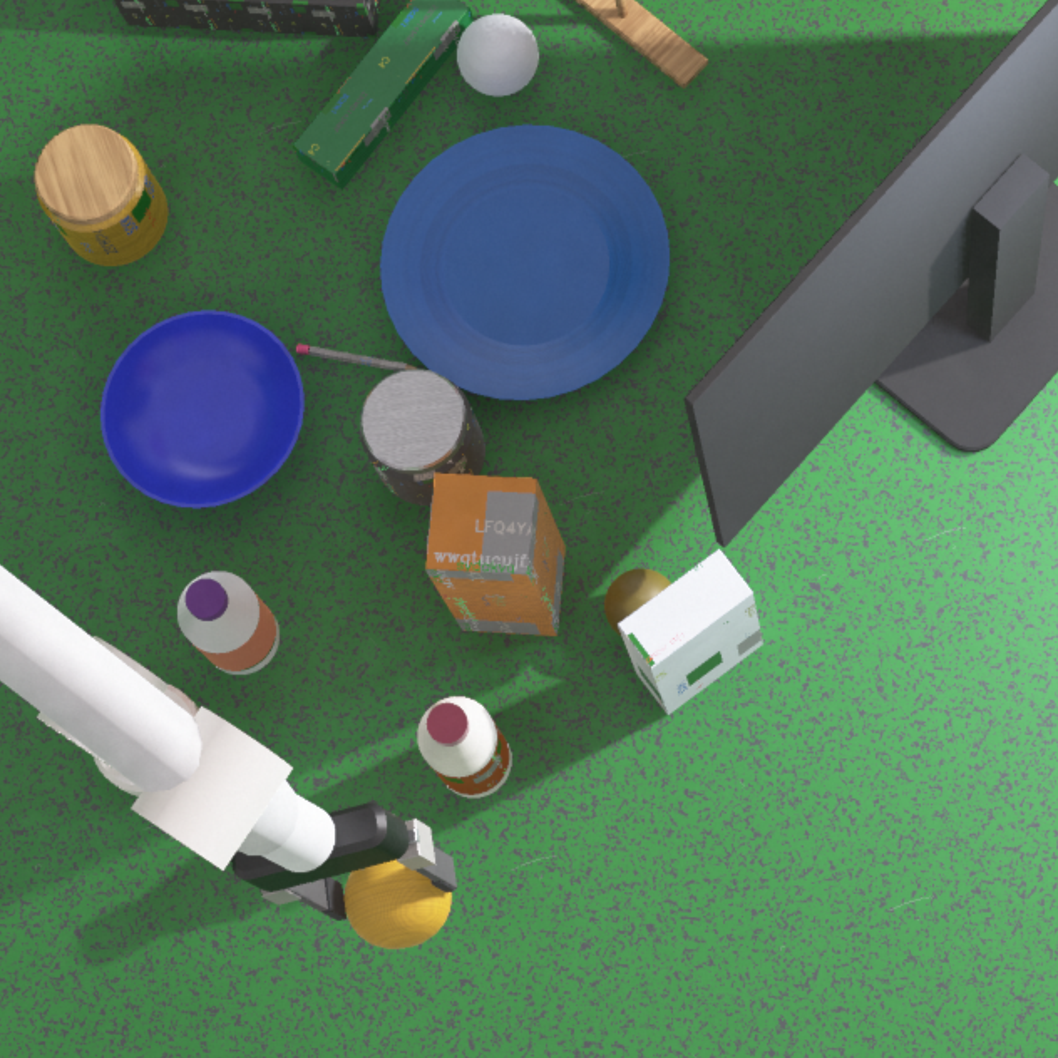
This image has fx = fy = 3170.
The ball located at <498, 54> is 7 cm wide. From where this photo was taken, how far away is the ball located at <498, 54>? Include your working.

Actual size ≈ 7.0 cm (given)
Edges: (468, 26), (526, 84)
Size in pixels = √((526 - 468)² + (84 - 26)²) = 82 px
Distance = focal length × actual size / size in pixels = 3170 × 7.0 / 82 = 270.6 cm
